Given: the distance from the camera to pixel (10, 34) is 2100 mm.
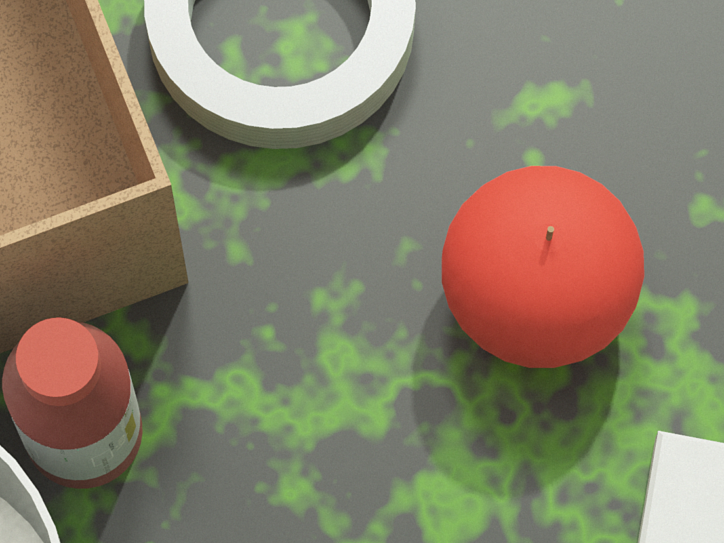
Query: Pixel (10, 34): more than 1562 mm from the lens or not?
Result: Yes.
